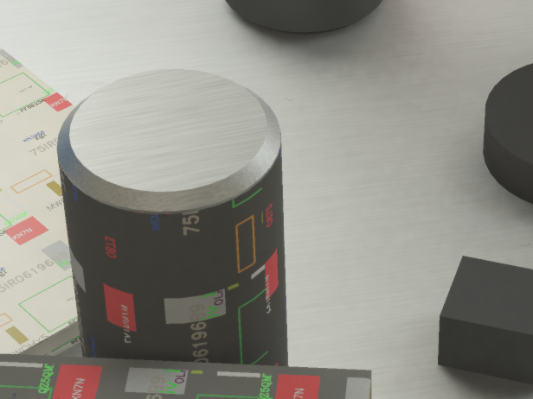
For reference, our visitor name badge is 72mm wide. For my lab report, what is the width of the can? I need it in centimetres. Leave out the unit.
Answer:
6.4
